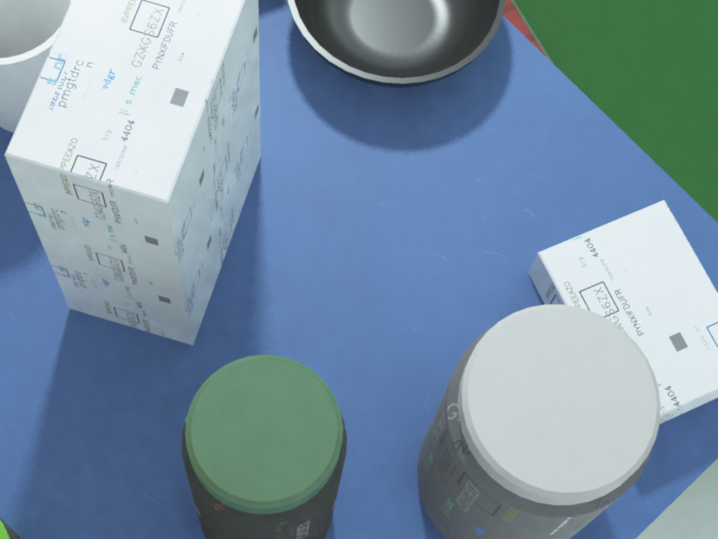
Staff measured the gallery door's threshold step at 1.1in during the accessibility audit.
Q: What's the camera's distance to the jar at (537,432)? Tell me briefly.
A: Approximately 19.3in.
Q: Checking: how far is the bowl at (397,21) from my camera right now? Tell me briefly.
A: 27.7in, roughly.
